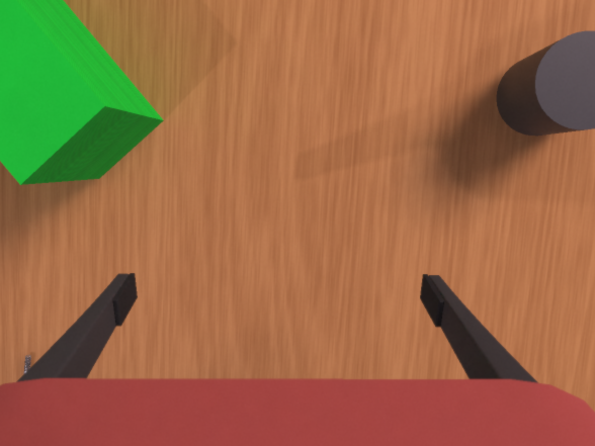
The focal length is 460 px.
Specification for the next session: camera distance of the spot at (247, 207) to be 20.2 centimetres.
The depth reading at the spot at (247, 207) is 23.4 centimetres.
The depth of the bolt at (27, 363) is 25 centimetres.
